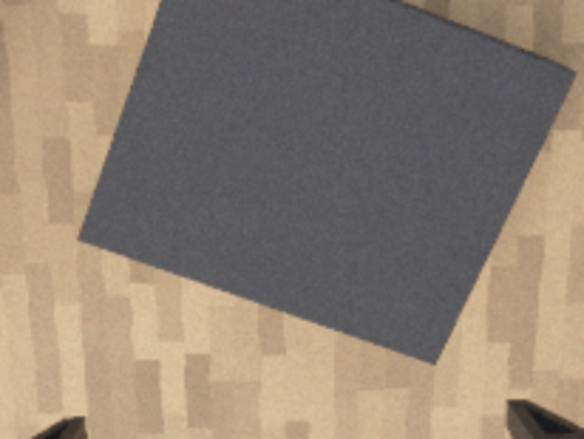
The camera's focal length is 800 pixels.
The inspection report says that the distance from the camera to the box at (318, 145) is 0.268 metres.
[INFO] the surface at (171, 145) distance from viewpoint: 0.267 metres.
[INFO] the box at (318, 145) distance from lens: 0.268 metres.
